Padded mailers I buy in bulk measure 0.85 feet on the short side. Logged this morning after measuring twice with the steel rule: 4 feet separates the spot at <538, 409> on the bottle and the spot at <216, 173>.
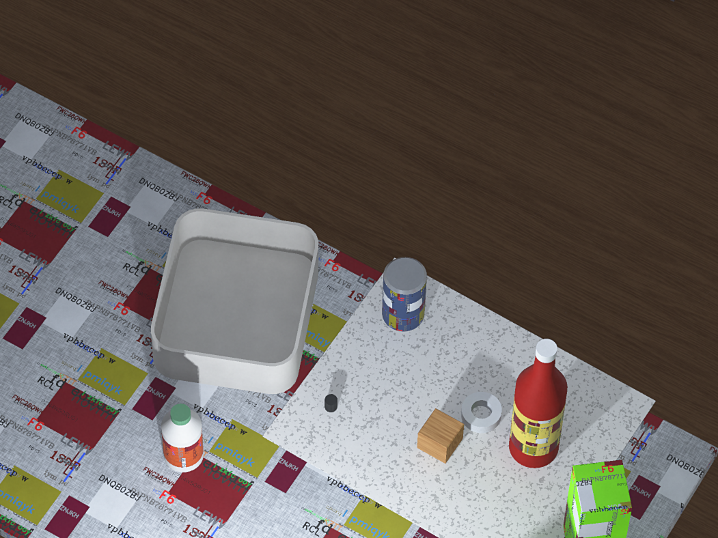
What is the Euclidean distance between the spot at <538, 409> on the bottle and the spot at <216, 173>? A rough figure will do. 4 feet
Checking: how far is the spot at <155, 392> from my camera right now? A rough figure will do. approximately 12 feet
